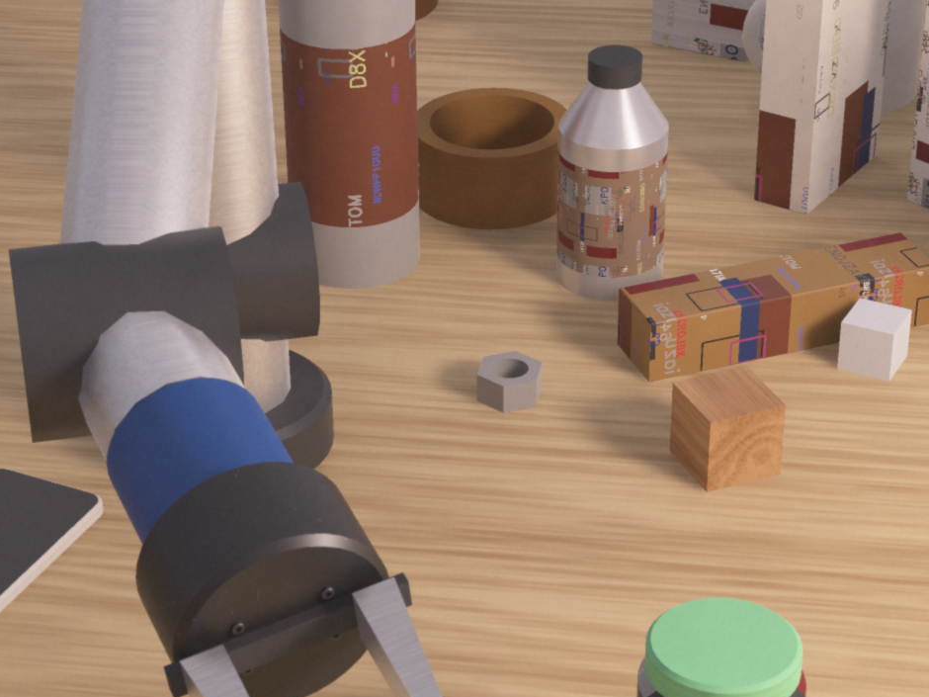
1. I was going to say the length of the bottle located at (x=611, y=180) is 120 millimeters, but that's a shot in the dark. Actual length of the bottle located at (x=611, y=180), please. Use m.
The span of the bottle located at (x=611, y=180) along its longest direction is 0.14 m.
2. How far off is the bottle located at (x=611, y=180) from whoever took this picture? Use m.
The camera sees the bottle located at (x=611, y=180) at a depth of 1.37 m.
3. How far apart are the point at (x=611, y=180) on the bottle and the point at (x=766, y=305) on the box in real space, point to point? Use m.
The Euclidean distance from the point at (x=611, y=180) on the bottle to the point at (x=766, y=305) on the box measures 0.11 m.
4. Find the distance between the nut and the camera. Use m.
The range from the camera to the nut is 1.31 m.
